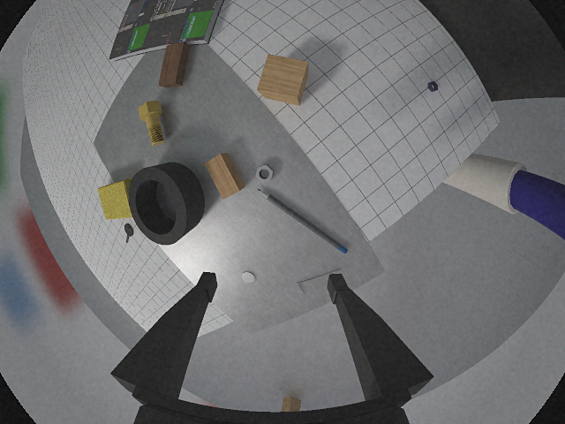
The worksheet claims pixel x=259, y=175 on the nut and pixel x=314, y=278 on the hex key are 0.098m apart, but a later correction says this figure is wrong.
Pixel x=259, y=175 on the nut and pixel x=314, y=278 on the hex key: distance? Around 0.166m
